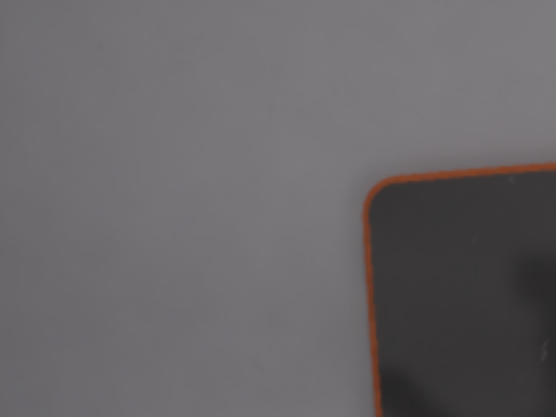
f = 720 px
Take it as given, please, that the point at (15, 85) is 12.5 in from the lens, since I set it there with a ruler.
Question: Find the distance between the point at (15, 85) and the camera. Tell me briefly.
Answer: That's given as 12.5 in.

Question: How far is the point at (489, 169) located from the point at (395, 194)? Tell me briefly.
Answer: 1.3 in

